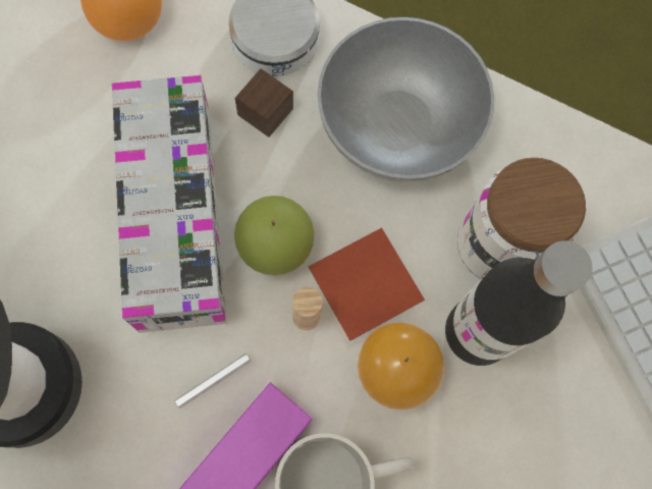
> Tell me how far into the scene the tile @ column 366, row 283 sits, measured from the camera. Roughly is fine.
69 centimeters
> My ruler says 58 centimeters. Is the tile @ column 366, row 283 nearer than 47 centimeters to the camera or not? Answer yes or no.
no
